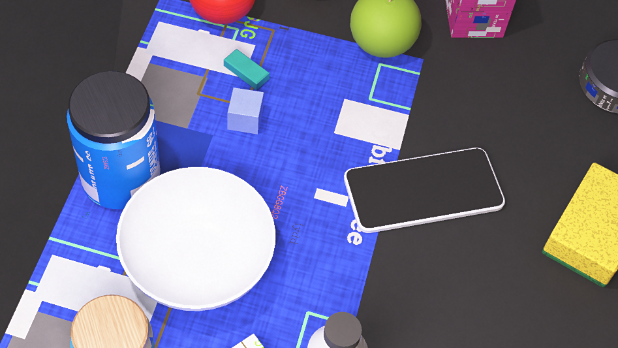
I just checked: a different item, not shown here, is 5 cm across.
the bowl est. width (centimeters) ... 16
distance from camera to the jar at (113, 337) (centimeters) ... 89
